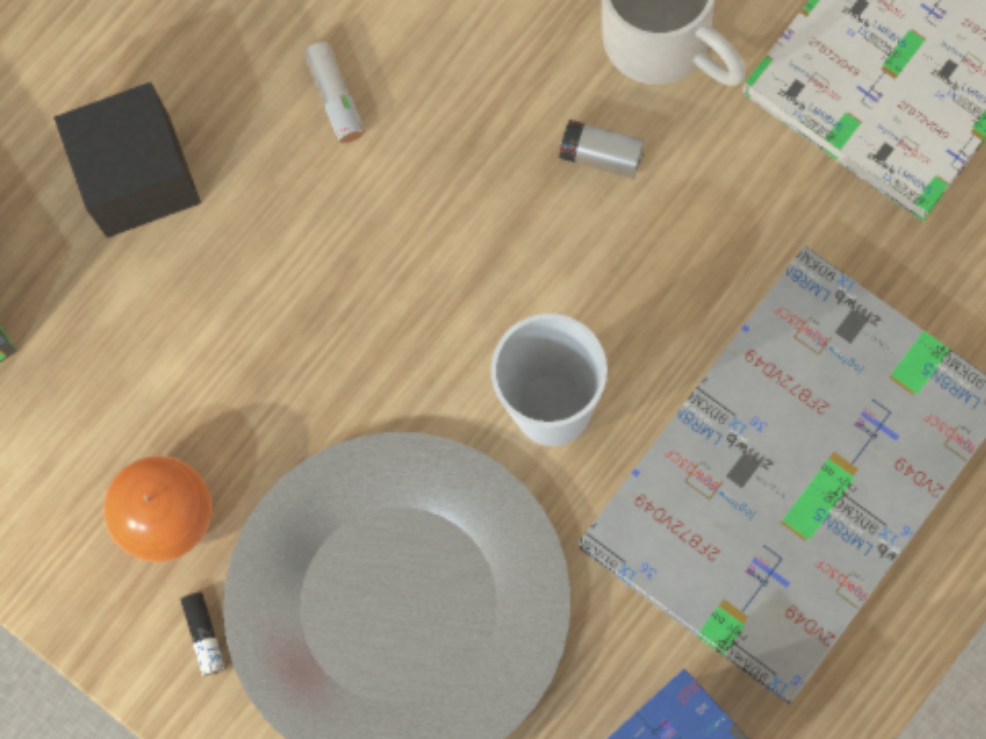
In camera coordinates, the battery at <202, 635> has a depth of 1.47m.
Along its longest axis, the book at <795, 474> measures 0.24m.
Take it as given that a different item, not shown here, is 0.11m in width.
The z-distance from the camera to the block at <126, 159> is 1.48m.
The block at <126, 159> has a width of 0.07m.
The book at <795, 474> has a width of 0.16m.
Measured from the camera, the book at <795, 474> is 1.48m away.
